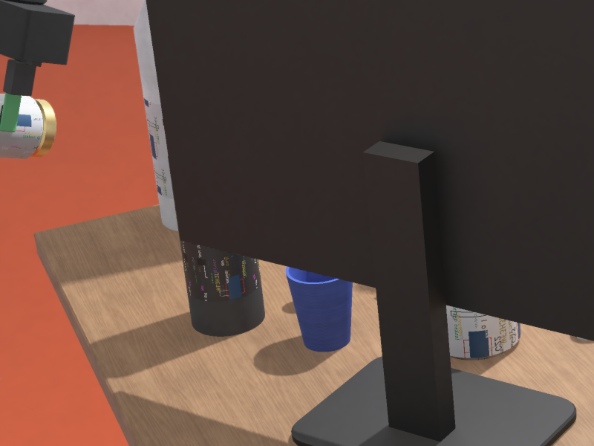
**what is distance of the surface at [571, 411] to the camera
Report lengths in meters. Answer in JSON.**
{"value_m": 1.69}

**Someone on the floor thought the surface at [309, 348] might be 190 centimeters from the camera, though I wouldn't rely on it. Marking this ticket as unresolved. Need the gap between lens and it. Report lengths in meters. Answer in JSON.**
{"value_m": 1.86}

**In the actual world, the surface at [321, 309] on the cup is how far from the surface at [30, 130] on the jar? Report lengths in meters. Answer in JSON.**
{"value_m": 0.33}

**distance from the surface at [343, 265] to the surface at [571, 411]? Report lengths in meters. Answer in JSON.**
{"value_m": 0.24}

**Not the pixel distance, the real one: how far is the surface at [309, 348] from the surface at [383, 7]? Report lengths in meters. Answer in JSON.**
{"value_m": 0.44}

